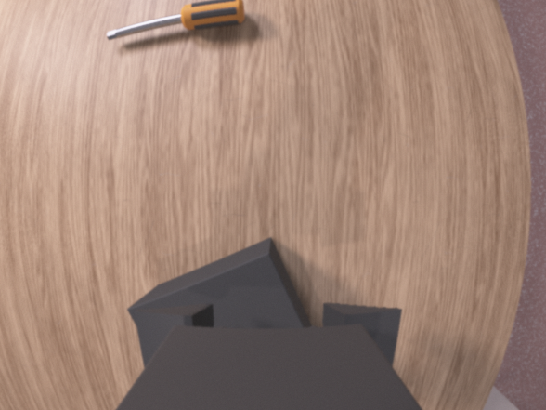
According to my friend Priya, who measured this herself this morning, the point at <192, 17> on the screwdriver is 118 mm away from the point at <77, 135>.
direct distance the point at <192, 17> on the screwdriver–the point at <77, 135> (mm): 118
